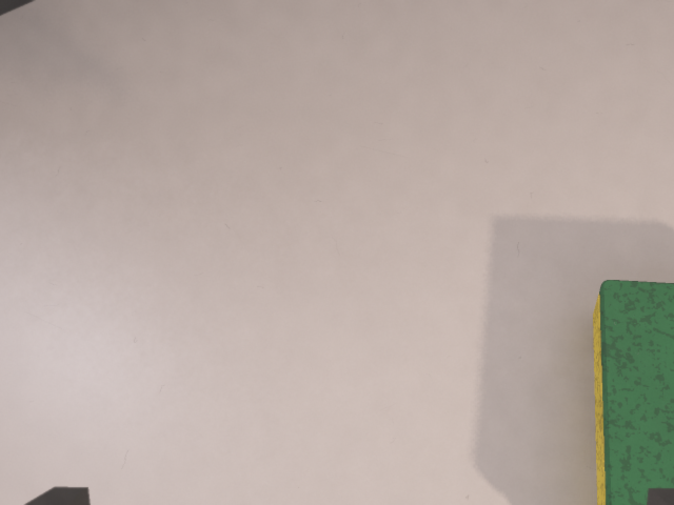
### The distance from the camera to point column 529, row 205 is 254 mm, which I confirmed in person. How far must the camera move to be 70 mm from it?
That would be 184 mm.

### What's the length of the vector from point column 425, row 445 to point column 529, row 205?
111 mm

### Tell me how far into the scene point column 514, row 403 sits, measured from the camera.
210 mm from the camera.

